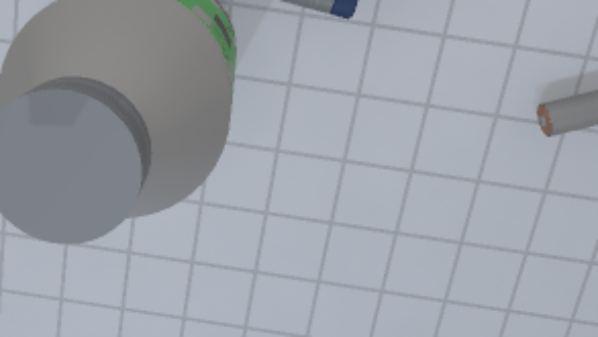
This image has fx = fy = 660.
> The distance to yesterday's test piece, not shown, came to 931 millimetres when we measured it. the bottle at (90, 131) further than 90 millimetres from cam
yep
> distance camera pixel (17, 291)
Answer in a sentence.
The range from the camera to pixel (17, 291) is 305 millimetres.
